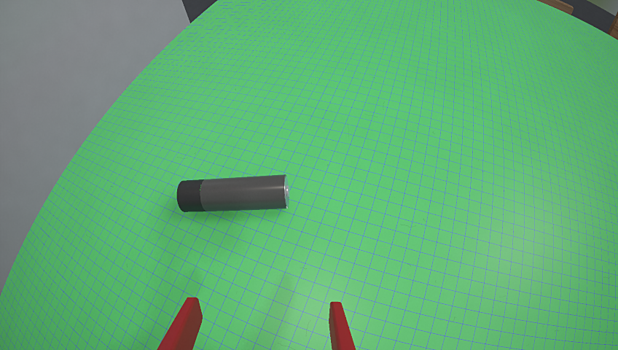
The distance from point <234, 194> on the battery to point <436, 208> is 12.7 cm.
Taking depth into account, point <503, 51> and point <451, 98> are 12.6 cm apart.
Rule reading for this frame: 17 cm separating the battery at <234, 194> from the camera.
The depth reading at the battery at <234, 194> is 17 cm.
